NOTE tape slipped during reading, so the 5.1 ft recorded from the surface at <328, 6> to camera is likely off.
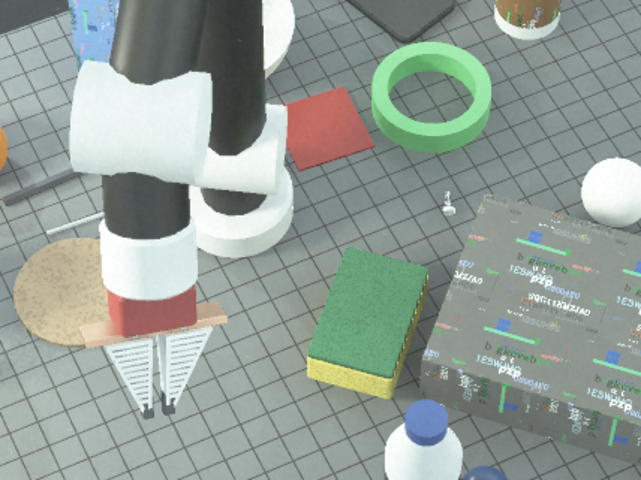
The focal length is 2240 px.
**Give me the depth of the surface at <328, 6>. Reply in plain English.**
The surface at <328, 6> has a depth from the camera of 6.5 ft.

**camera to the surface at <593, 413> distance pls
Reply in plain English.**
In camera coordinates, the surface at <593, 413> has a depth of 5.5 ft.

